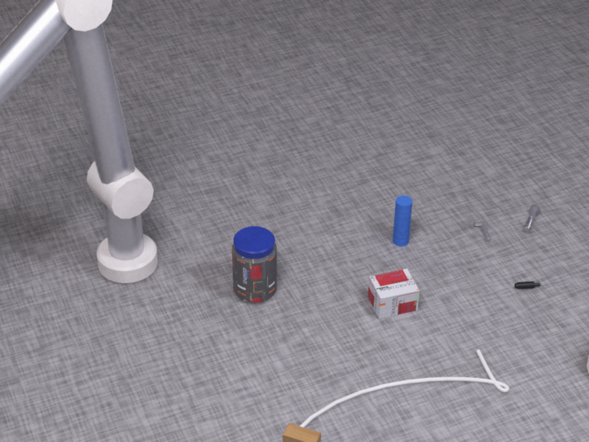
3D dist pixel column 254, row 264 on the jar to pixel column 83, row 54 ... 43 cm
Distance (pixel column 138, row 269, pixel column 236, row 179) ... 31 cm
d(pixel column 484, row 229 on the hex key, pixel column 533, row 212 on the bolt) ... 10 cm
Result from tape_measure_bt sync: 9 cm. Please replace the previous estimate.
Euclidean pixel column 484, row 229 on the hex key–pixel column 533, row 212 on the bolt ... 9 cm
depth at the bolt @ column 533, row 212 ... 202 cm
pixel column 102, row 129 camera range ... 173 cm
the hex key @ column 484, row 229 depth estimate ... 200 cm
